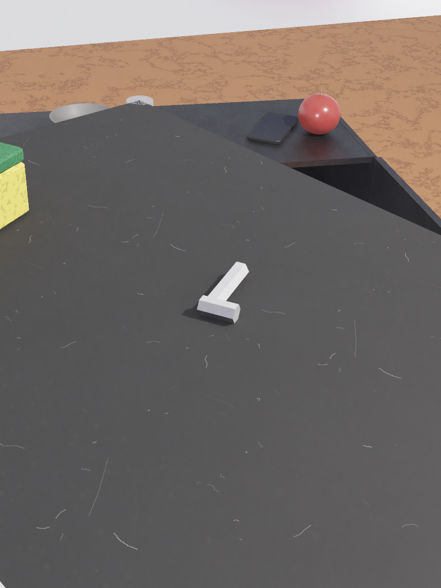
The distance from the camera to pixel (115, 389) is 29.2 cm.
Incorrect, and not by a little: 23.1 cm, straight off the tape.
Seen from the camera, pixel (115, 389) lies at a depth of 23.1 cm.
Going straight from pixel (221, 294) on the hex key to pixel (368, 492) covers 8.4 cm.
